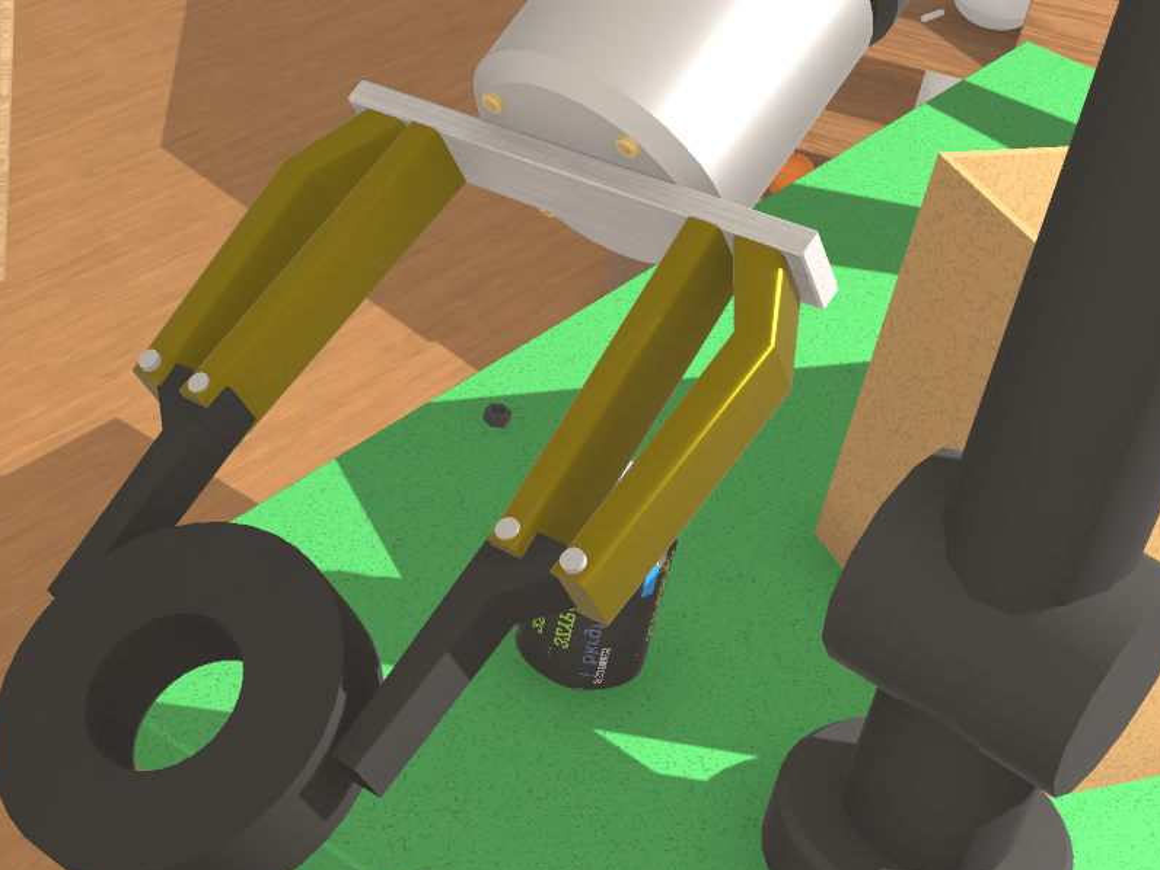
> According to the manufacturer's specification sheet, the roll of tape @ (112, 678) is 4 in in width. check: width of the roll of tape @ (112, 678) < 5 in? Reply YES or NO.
YES.
